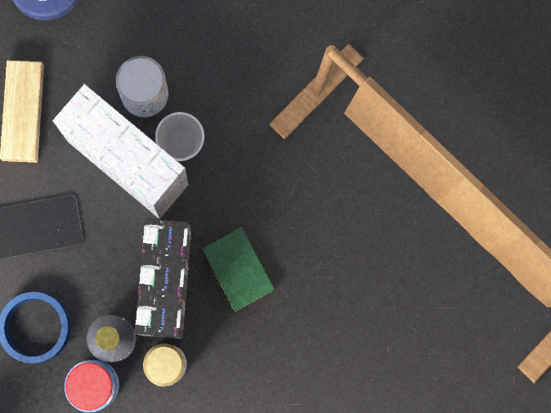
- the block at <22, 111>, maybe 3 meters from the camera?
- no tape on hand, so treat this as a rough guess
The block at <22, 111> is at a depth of 2.22 meters.
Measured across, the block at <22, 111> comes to 0.05 meters.
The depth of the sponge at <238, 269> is 2.18 meters.
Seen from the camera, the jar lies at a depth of 2.06 meters.
